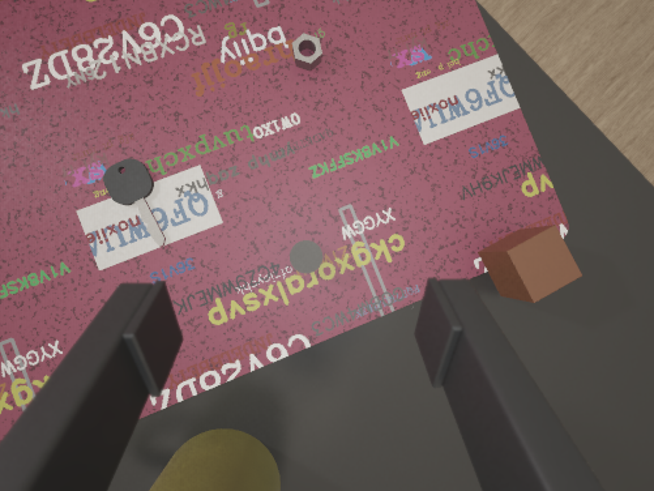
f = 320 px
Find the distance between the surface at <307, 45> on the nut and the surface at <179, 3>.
0.081 m
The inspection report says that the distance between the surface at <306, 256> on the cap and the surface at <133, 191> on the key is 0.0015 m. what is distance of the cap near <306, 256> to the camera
0.176 m
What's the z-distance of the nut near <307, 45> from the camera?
0.193 m
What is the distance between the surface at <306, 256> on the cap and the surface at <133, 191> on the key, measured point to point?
That 0.0015 m doesn't fit this picture. I'd estimate 0.106 m.
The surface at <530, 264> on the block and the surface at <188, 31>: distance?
0.235 m
